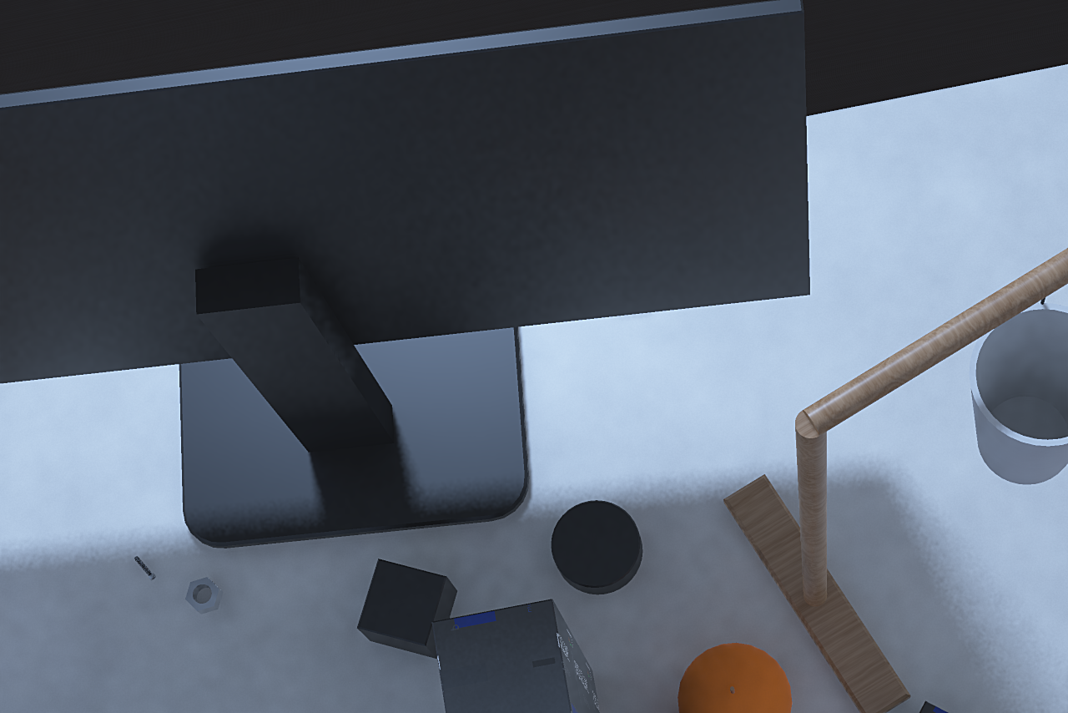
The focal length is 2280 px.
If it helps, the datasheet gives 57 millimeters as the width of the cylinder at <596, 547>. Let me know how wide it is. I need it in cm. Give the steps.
Actual size = 5.7 cm (your figure)
So the width is 5.7 cm.
